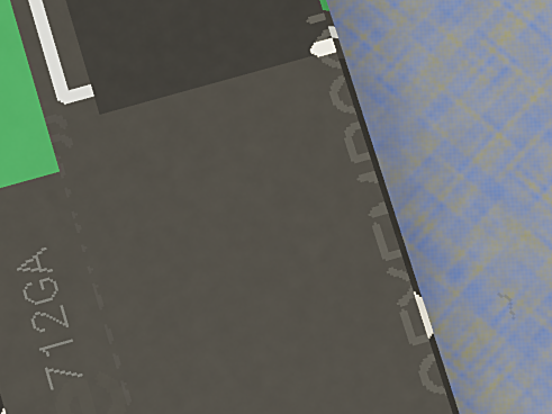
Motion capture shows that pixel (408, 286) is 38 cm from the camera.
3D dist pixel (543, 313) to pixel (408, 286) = 4.3 cm
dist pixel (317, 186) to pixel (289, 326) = 1.6 cm
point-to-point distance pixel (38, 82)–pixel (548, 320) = 7.2 cm
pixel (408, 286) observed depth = 38 cm
